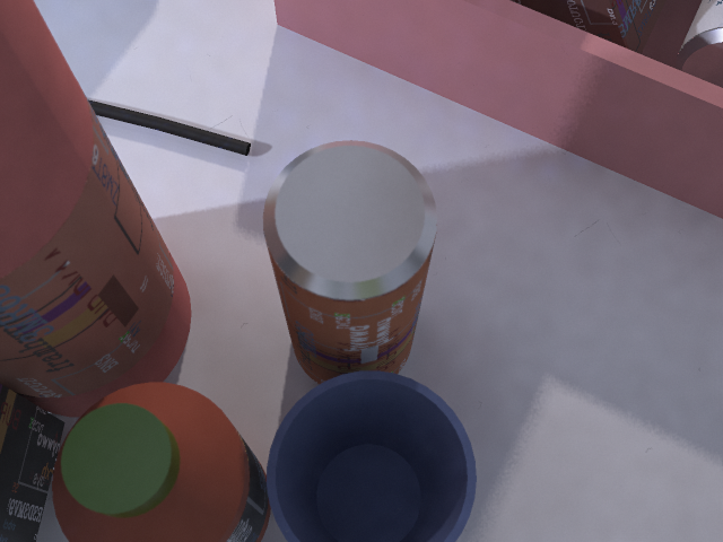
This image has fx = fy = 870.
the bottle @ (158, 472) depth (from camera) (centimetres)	23.7
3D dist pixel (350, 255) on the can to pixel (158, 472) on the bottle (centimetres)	8.1
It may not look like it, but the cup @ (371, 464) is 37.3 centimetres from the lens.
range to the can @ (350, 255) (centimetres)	26.3
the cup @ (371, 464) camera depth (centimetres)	37.3
